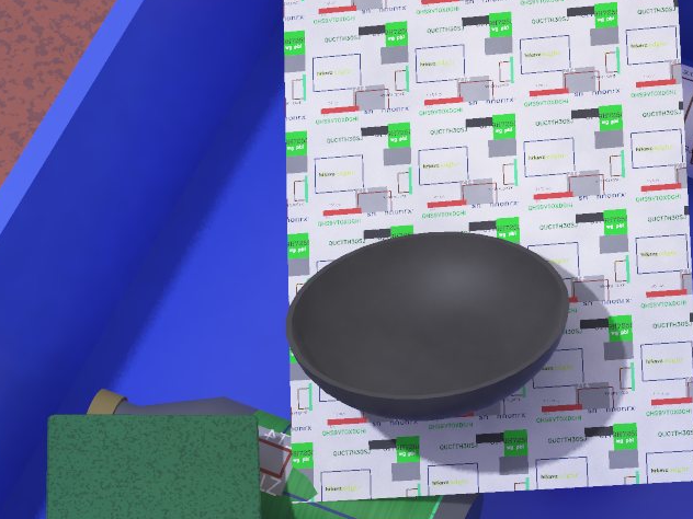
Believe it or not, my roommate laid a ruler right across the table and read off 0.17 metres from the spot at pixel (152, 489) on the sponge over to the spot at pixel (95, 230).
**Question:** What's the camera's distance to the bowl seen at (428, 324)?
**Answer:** 1.61 metres

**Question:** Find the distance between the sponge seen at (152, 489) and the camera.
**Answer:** 1.56 metres

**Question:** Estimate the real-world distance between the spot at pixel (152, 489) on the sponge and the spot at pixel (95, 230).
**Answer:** 0.17 metres

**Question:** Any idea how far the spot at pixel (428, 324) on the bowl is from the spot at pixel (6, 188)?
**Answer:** 0.24 metres

